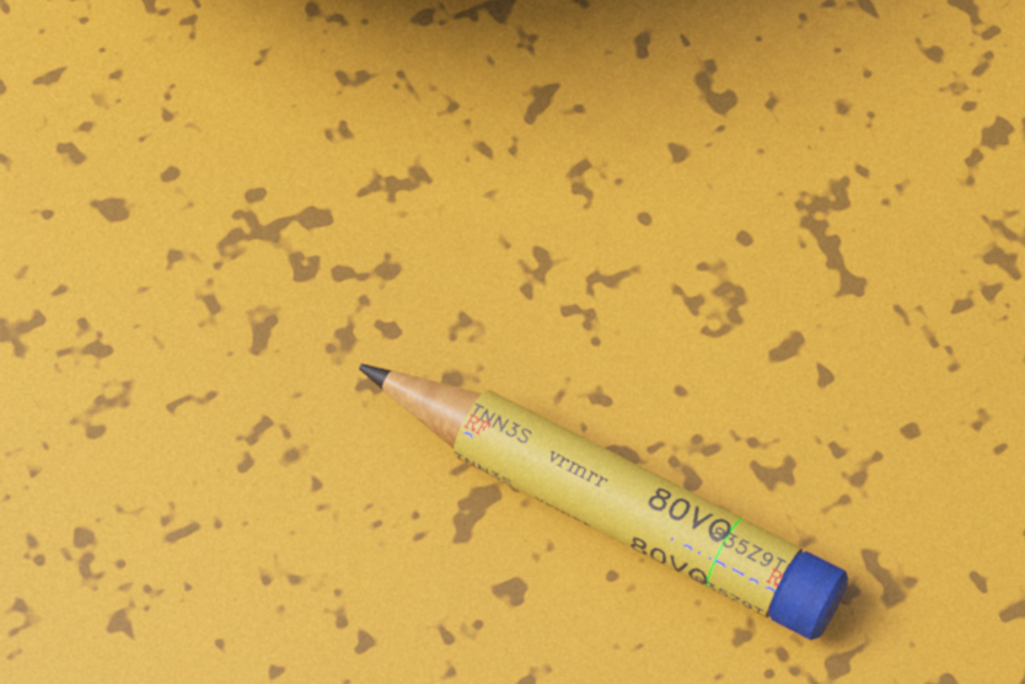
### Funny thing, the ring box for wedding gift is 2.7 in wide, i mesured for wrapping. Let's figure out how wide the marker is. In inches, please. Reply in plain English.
Something like 0.5 in.

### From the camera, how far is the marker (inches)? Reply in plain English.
19.8 in from the camera.

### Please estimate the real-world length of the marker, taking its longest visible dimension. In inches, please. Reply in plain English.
It measures roughly 4 in.

